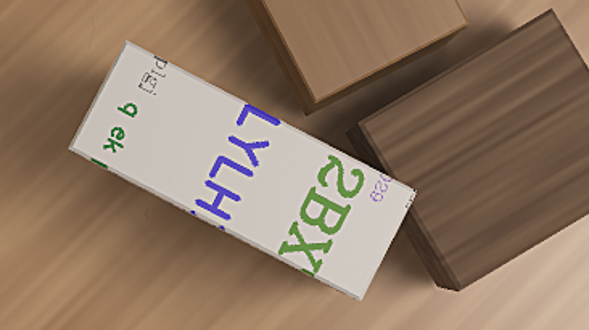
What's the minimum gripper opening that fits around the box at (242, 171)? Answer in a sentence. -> The box at (242, 171) has a width of 2.8cm.
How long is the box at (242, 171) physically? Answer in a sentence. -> The true length of the box at (242, 171), not its pixel size, is 7.4cm.
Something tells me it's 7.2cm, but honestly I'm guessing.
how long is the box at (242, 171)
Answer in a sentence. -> The span of the box at (242, 171) along its longest direction is 7.4cm.
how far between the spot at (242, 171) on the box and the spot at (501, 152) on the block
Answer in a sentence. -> As the crow flies, the spot at (242, 171) on the box to the spot at (501, 152) on the block is 8cm.
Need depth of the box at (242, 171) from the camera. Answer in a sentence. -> In camera coordinates, the box at (242, 171) has a depth of 34.3cm.
